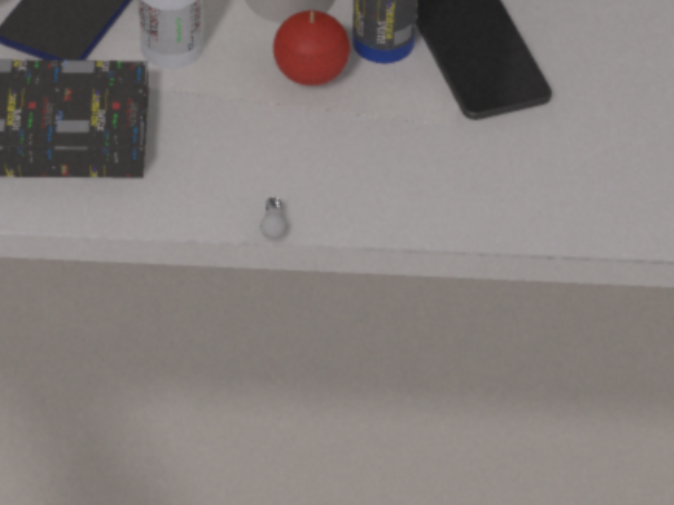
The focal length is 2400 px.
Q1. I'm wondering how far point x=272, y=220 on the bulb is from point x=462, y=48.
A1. about 0.24 m

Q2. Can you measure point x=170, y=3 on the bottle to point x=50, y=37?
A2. about 0.12 m

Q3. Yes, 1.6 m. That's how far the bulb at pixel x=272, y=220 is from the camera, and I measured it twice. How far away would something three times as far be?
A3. 4.8 m

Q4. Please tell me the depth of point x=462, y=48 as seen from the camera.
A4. about 1.72 m

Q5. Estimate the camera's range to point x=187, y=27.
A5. about 1.69 m

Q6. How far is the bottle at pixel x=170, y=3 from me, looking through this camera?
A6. about 1.67 m

